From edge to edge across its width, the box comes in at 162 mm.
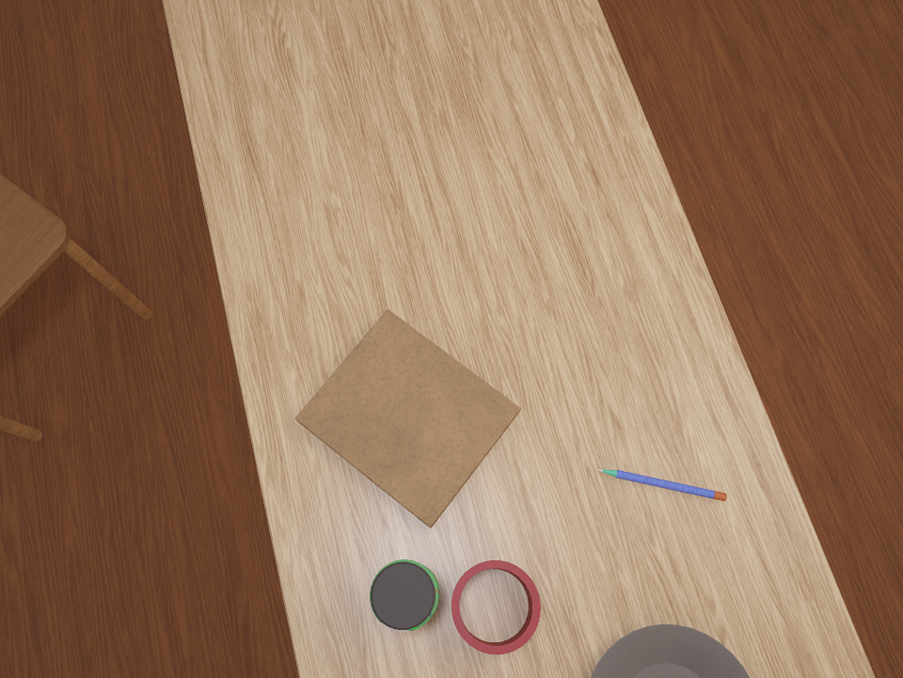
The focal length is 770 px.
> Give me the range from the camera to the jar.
The depth is 583 mm.
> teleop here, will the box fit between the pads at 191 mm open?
Yep.
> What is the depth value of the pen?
The camera is 708 mm from the pen.
